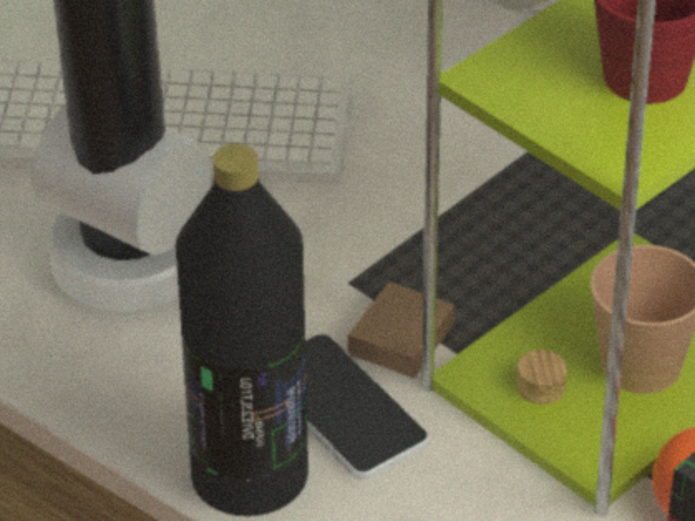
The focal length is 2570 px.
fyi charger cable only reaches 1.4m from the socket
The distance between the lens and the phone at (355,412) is 1.98m.
